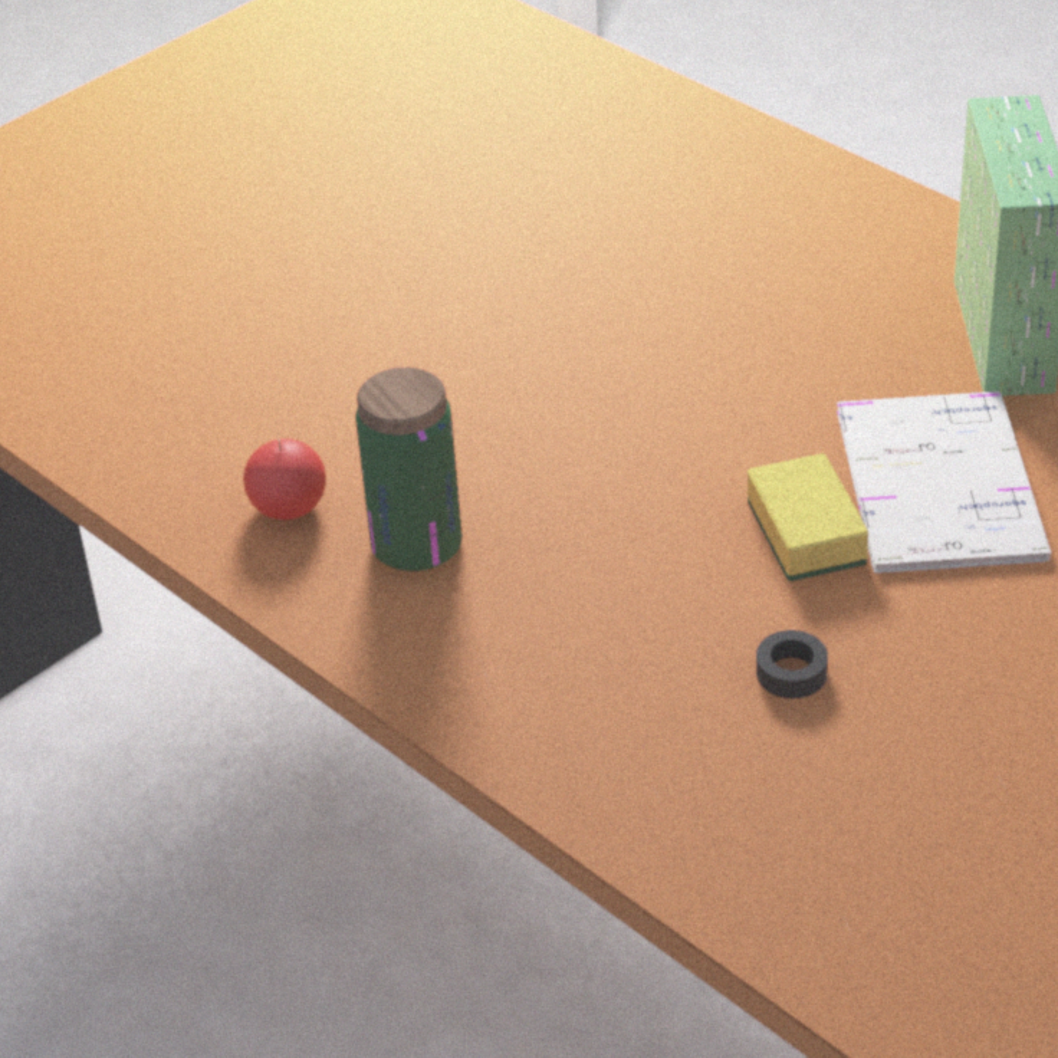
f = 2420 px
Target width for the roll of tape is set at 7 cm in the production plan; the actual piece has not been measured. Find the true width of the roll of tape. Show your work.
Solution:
Distance from the camera ~ 176.7 cm
Opposite edges: (756, 664), (827, 664)
Size in the image = 827 - 756 = 71 px
True size = distance from the camera * size in the image / focal length = 176.7 * 71 / 2420 = 5.2 cm
